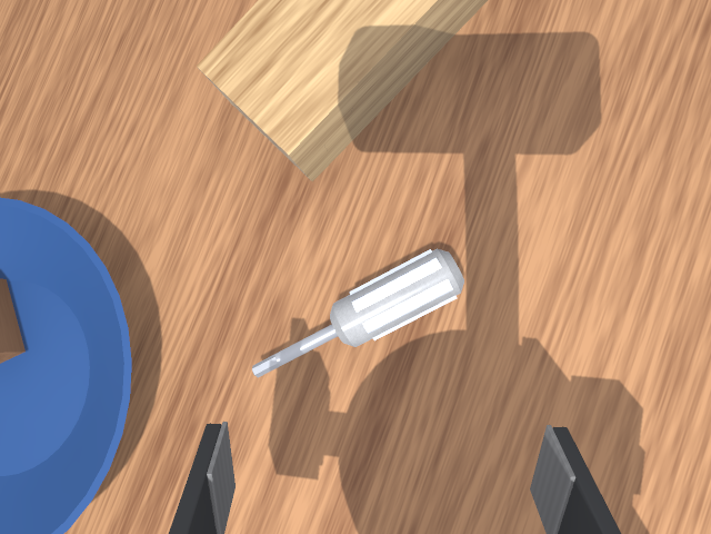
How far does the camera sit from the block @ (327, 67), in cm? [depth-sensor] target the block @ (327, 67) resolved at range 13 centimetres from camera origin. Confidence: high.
13 centimetres

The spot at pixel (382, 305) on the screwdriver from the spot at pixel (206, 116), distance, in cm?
approx. 9 centimetres

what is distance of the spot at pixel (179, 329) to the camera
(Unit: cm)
approx. 15 centimetres

